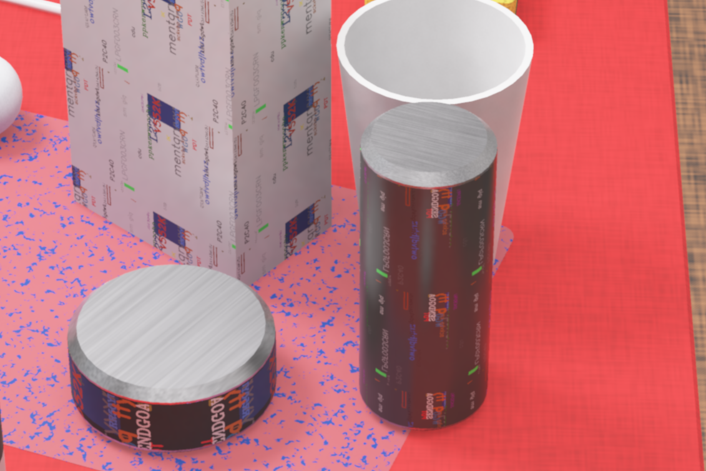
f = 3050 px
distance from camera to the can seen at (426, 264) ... 1.18 m
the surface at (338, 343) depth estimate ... 1.28 m
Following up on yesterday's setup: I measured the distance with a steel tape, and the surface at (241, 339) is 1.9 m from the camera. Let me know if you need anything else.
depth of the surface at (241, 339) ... 1.9 m
